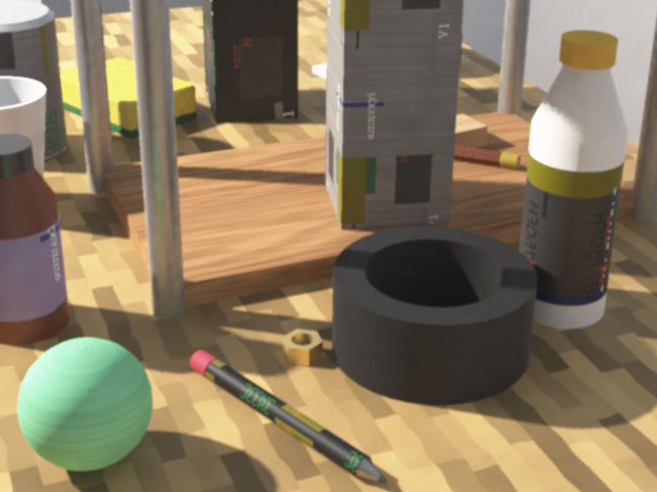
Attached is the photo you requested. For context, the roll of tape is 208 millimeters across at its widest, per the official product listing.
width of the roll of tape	208 millimeters
